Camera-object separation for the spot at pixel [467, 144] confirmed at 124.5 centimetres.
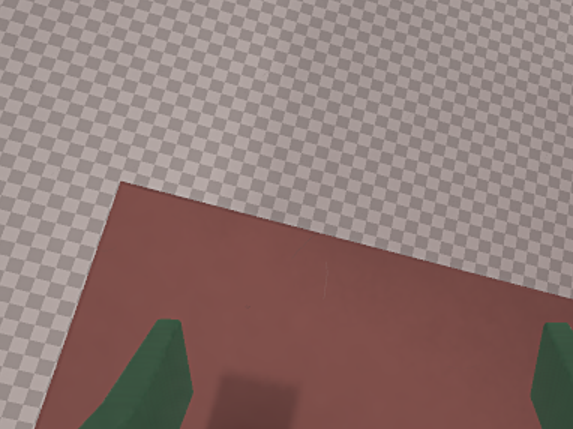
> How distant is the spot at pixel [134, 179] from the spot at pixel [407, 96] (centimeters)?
58.8 centimetres
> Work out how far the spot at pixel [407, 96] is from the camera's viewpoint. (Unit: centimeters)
127.1 centimetres
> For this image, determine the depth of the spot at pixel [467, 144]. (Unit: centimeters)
124.5 centimetres
